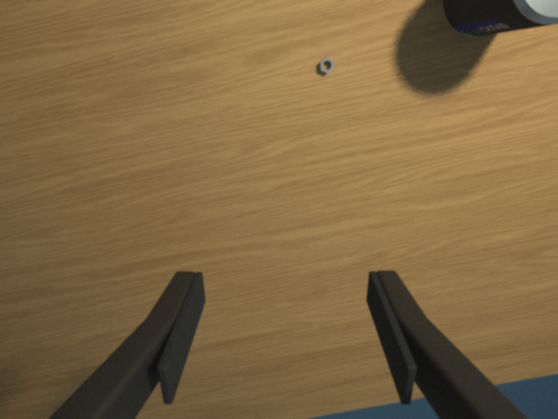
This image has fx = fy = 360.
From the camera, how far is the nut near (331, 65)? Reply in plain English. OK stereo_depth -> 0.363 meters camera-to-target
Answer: 0.363 meters from the camera.
